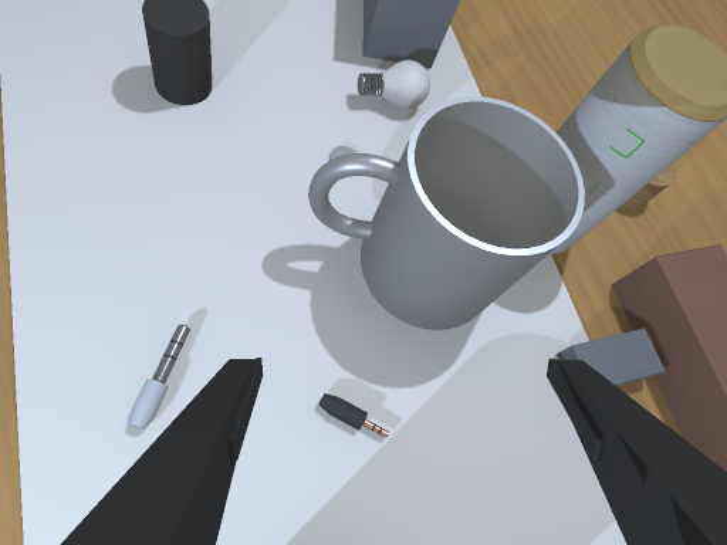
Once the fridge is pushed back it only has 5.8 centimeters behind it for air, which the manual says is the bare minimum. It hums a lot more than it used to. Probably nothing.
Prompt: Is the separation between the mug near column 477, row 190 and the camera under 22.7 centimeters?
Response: No.

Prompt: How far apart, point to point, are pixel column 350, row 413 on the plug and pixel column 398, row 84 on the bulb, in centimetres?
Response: 20.3

